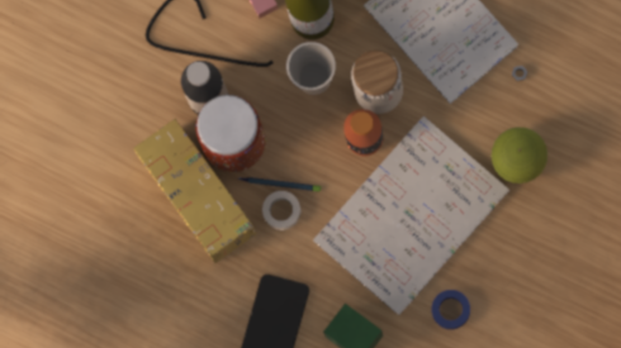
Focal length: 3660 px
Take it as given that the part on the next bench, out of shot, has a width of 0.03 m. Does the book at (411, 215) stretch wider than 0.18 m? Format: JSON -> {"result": false}
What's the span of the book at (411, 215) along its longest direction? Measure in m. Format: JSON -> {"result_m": 0.22}
